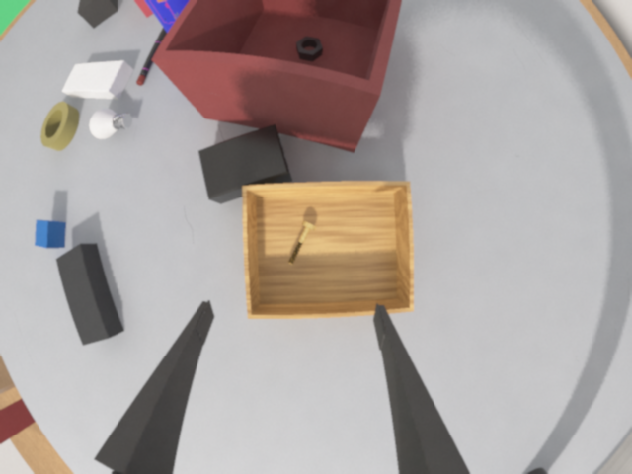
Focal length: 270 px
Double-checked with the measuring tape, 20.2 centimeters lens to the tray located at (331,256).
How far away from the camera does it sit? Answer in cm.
20.2 centimeters from the camera.

